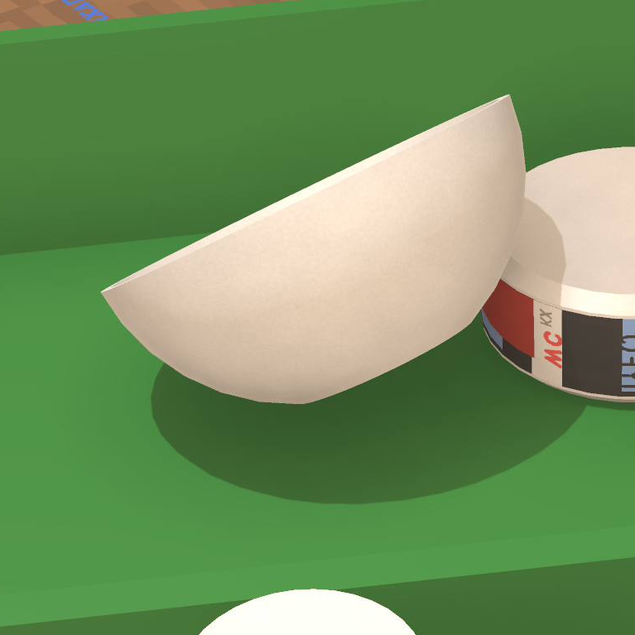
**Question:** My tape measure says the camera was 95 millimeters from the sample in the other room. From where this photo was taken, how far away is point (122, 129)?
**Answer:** 605 millimeters.

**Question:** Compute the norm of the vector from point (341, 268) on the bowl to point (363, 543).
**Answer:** 74 millimeters.

